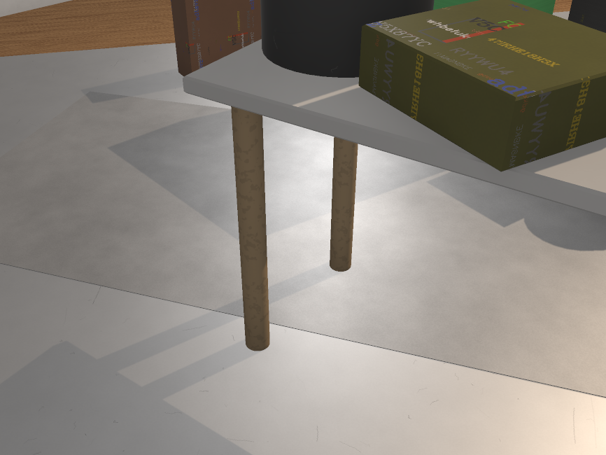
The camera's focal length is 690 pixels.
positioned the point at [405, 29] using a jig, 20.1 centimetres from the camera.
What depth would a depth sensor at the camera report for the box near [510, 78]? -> Around 17 centimetres
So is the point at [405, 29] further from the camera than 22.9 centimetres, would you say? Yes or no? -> No
